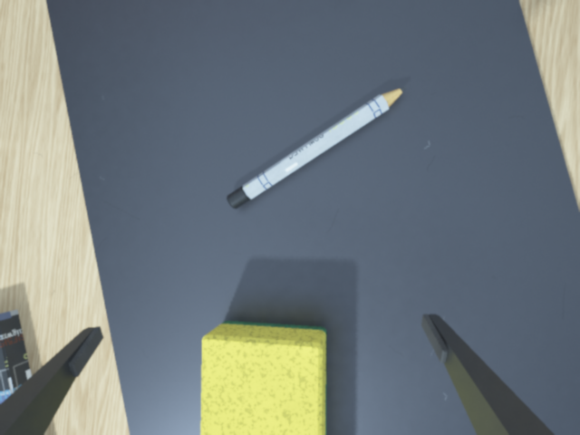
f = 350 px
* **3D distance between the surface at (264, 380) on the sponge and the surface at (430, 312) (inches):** 4
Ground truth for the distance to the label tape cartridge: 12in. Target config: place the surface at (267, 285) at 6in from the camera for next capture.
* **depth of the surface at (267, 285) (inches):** 9
